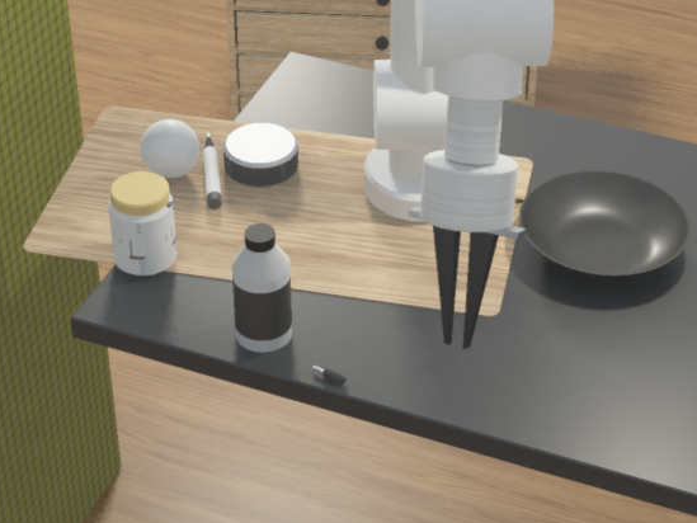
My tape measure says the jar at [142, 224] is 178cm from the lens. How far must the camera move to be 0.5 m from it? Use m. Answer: 1.28
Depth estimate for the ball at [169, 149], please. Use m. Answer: 1.92
